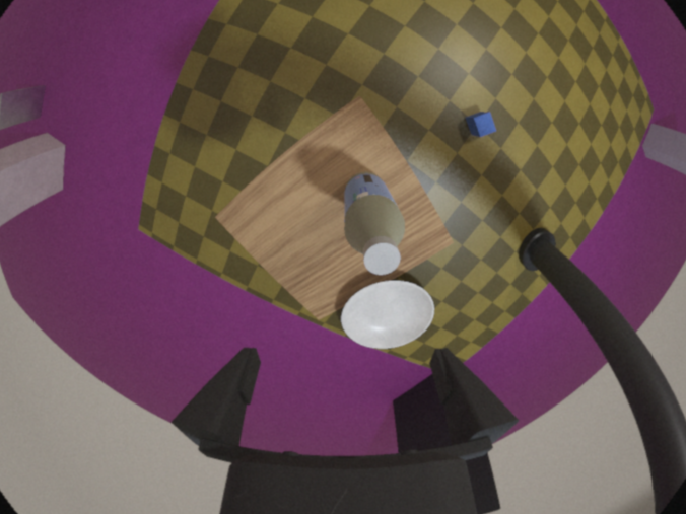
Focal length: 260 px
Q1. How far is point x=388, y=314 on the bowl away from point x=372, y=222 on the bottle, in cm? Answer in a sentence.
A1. The vector from point x=388, y=314 on the bowl to point x=372, y=222 on the bottle has a length of 31 centimeters.

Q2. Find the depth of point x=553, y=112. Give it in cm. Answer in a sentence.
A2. The camera is separated from point x=553, y=112 by 28 centimeters.

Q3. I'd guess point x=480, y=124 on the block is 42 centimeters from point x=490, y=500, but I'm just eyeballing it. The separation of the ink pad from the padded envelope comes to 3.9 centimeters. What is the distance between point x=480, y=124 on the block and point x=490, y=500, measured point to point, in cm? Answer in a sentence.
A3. Taking depth into account, point x=480, y=124 on the block and point x=490, y=500 are 162 centimeters apart.

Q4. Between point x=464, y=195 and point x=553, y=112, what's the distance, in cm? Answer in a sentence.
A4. A straight line from point x=464, y=195 to point x=553, y=112 would be 24 centimeters long.

